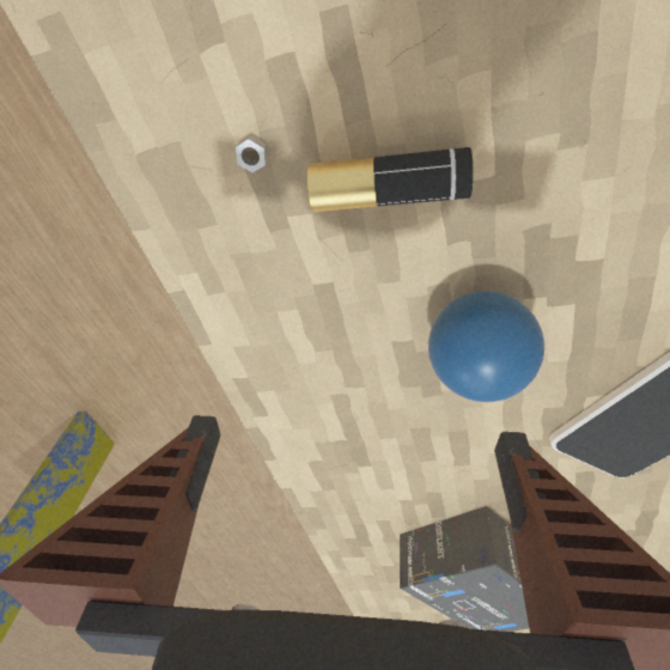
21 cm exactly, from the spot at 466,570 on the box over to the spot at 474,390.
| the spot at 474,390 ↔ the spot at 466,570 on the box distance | 21 cm. |
